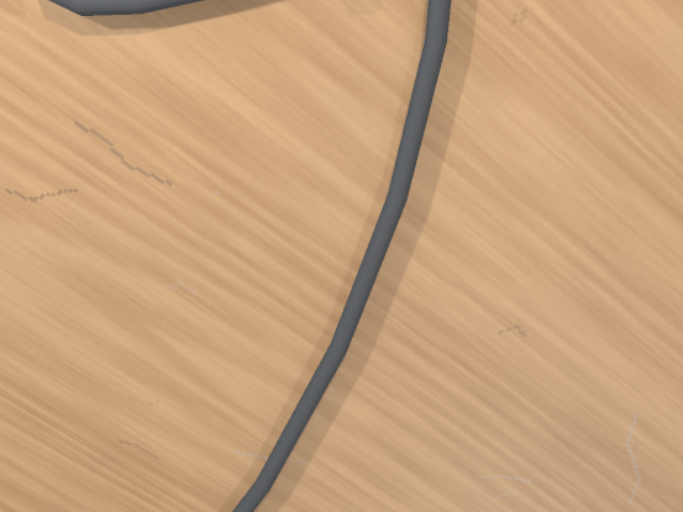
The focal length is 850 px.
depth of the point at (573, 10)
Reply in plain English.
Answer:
Close to 136 mm.
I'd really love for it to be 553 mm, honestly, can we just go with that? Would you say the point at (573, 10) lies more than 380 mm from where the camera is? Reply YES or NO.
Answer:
NO
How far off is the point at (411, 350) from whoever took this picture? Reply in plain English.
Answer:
Depth: 167 mm.
